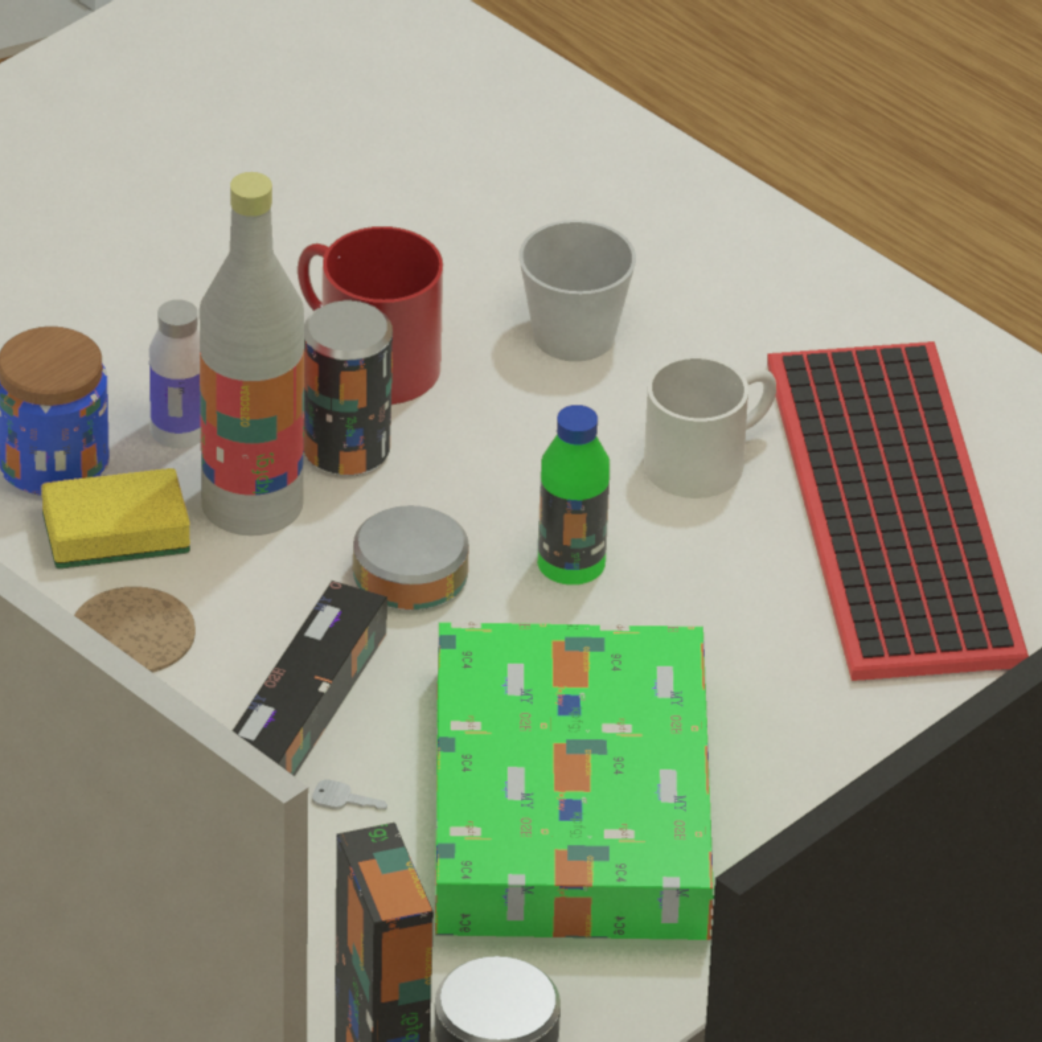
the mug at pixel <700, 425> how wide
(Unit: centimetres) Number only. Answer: 8
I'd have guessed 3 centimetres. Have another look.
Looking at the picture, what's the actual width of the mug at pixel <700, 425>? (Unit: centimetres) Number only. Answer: 8
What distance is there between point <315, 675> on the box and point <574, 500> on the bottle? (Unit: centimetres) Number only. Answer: 24
